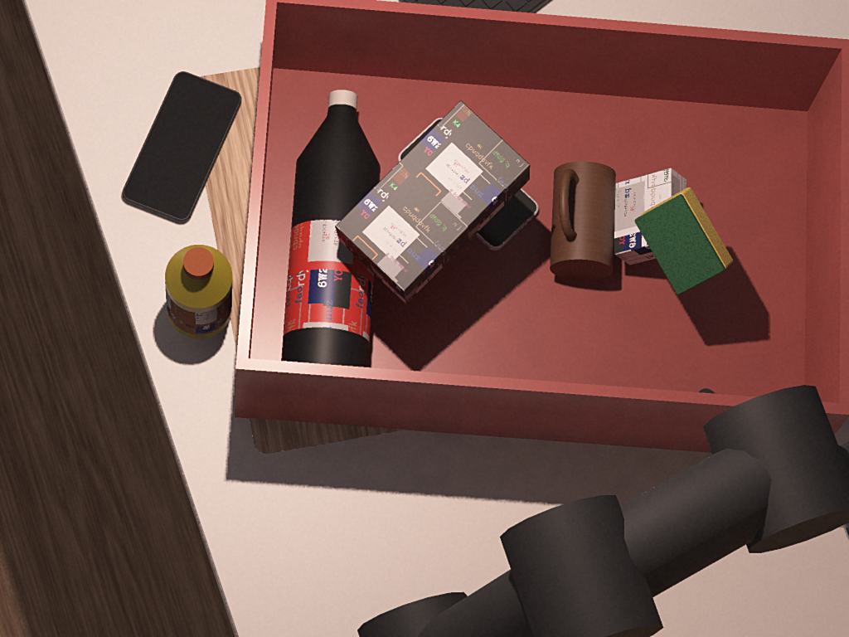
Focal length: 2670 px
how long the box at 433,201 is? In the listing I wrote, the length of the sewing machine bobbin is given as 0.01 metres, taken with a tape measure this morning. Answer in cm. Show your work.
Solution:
Depth ≈ 264.6 cm
Edges: (368, 266), (499, 136)
Apparent size = √((499 − 368)² + (266 − 136)²) = 185 px
Actual size = depth × apparent size ÷ focal length = 264.6 × 185 ÷ 2670 = 18.3 cm
